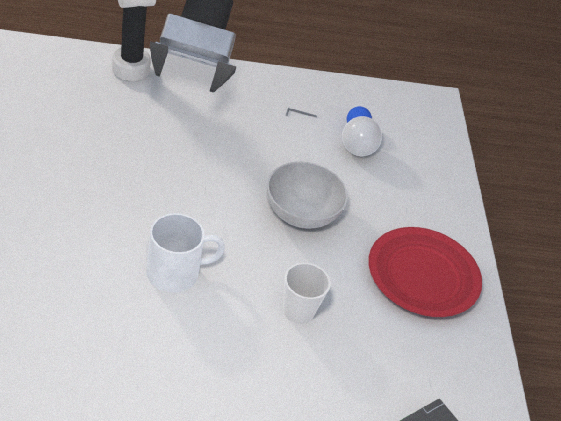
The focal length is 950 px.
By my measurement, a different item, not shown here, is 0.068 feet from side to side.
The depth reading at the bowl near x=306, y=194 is 5.4 feet.
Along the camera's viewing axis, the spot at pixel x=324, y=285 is 4.7 feet out.
